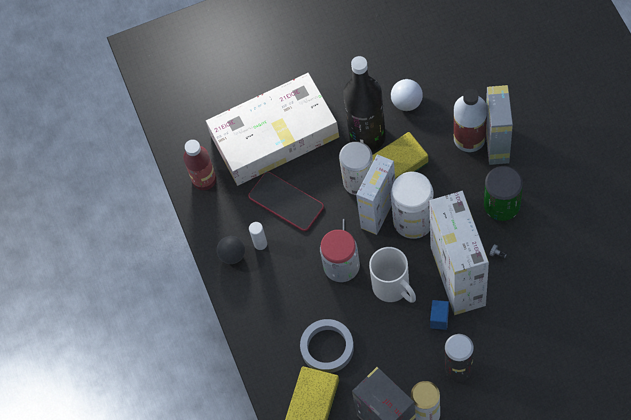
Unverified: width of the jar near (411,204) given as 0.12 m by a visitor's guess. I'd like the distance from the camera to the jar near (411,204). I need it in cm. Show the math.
True size ~ 7.2 cm
Opposite edges: (392, 205), (428, 205)
Size in the image = 428 - 392 = 36 px
Focal length ~ 1400 px
Depth = focal length * true size / size in the image = 1400 * 7.2 / 36 = 280.0 cm
